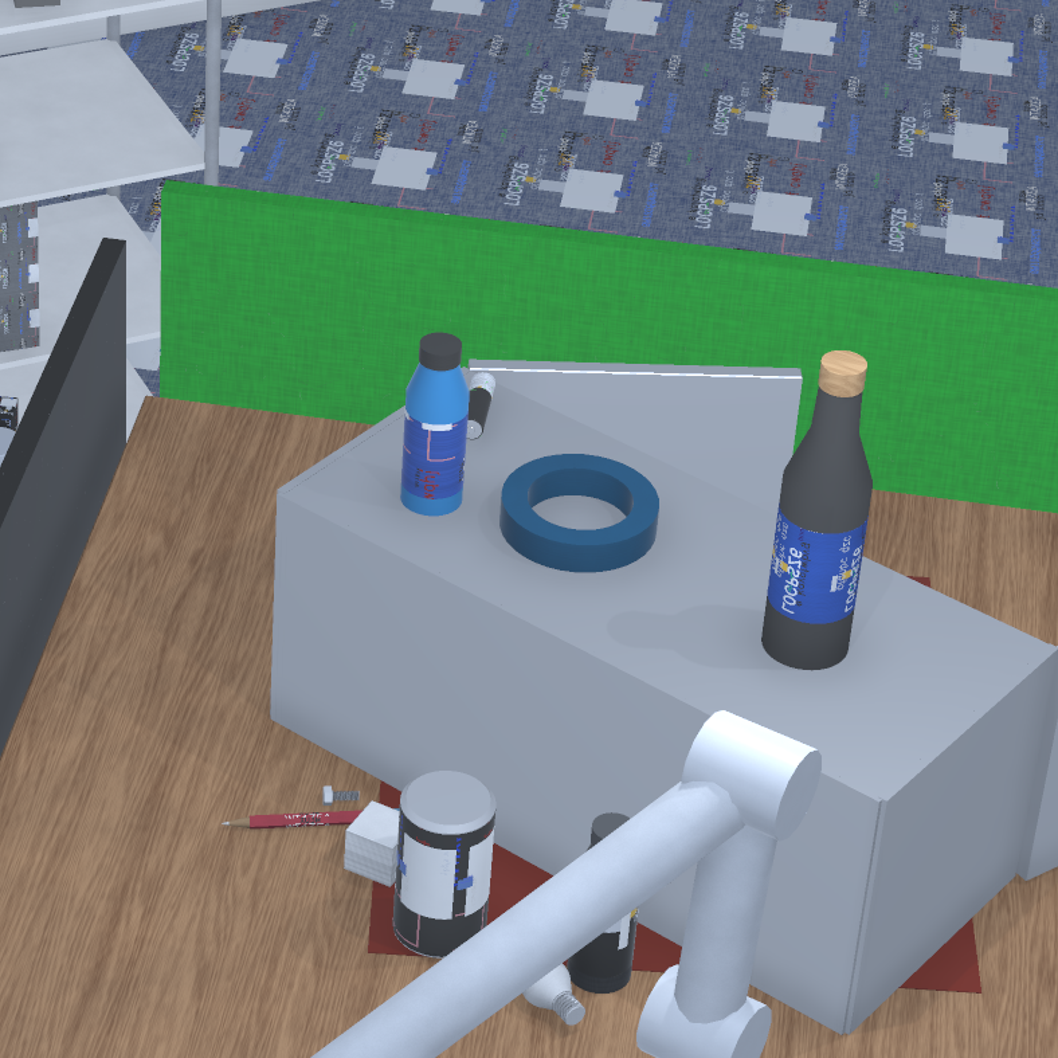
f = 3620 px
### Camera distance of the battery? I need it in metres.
2.69 m

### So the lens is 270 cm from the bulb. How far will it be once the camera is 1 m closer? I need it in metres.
1.7 m

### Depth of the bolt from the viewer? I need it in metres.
2.91 m

